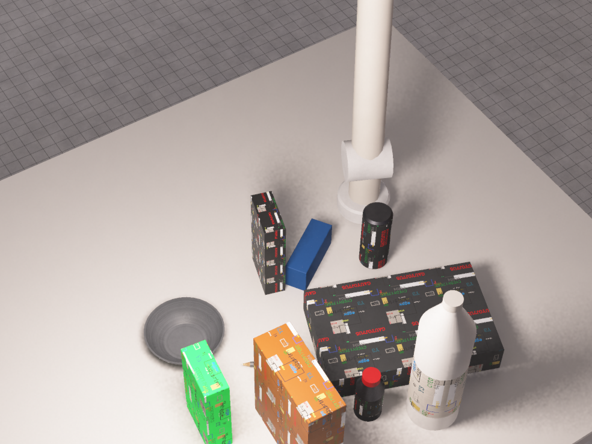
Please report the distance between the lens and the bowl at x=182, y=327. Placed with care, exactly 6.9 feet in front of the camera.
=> I'll go with the given 6.9 feet.
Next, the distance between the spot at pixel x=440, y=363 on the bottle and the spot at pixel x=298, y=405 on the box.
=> 0.8 feet
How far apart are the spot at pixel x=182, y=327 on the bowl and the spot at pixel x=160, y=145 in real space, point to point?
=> Straight line: 1.4 feet.
